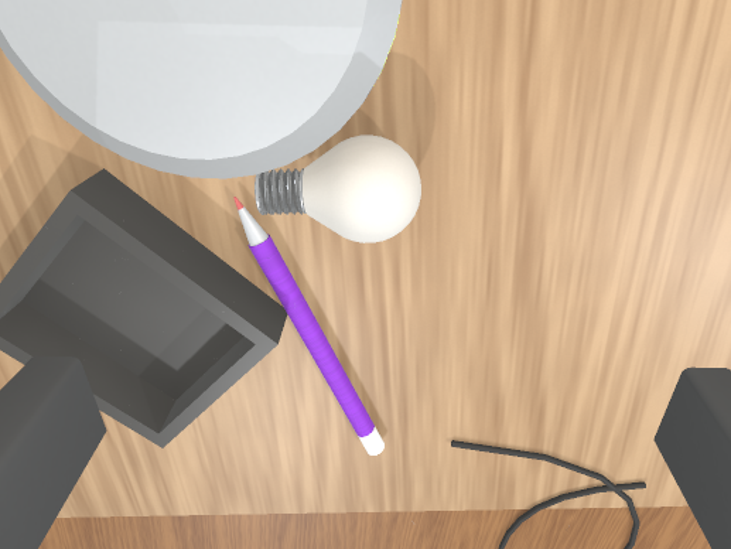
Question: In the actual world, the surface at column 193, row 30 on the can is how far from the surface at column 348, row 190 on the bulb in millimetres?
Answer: 112 millimeters

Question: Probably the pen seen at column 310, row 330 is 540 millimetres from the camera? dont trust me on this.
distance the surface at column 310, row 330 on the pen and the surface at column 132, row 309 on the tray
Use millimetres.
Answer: 81 millimeters

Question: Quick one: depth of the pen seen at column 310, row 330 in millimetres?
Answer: 236 millimeters

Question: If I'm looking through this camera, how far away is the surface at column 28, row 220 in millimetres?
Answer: 226 millimeters

